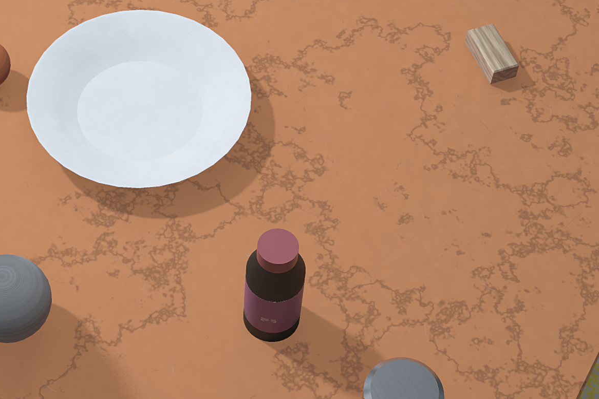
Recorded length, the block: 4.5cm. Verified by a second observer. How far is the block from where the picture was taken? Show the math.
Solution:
Real size = 4.5 cm (given)
Edge pixels: (476, 28), (507, 78)
Apparent size = sqrt((507 - 476)^2 + (78 - 28)^2) = 59 px
Focal length: about 1440 px
Distance from the camera = focal length * real size / apparent size = 1440 * 4.5 / 59 = 109.8 cm
